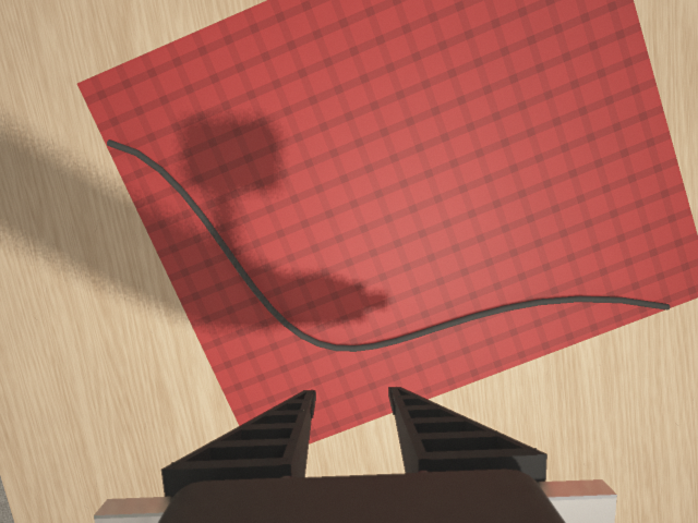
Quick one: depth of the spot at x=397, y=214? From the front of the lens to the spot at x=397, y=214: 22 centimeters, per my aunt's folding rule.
The camera is 22 centimeters from the spot at x=397, y=214.
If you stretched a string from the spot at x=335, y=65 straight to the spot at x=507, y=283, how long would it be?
17.6 centimeters
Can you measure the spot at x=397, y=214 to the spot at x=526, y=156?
Straight line: 8.8 centimeters.
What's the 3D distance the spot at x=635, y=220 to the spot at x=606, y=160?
I get 4.4 centimeters.
